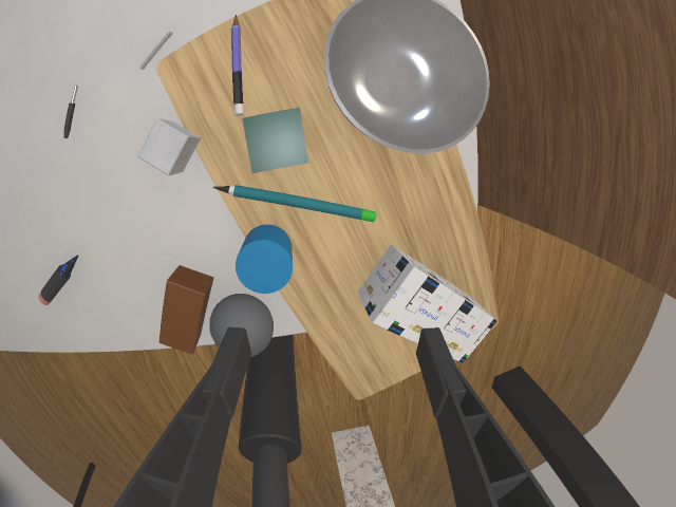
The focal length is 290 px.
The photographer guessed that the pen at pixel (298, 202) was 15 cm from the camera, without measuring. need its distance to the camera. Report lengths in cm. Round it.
24 cm.
